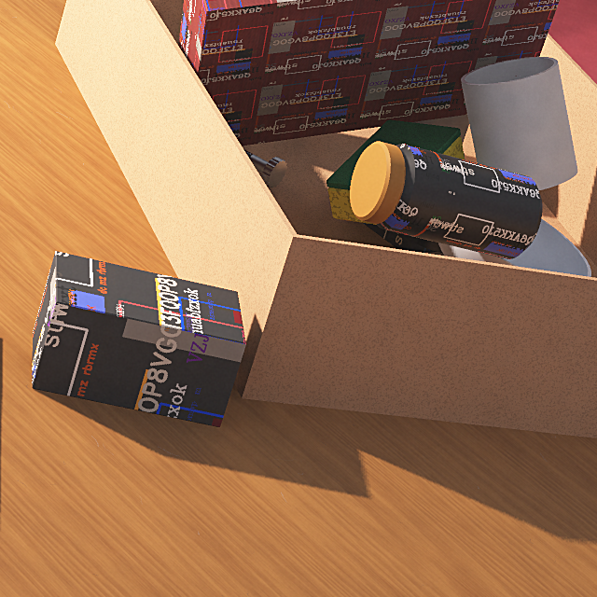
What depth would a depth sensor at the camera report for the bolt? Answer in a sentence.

It's about 1.95 meters away.

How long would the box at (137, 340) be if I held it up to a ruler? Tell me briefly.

Around 0.13 meters long.

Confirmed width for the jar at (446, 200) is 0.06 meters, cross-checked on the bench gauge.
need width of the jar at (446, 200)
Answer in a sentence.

The stated value is 0.06 meters.

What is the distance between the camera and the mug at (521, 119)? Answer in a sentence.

That's 1.86 meters.

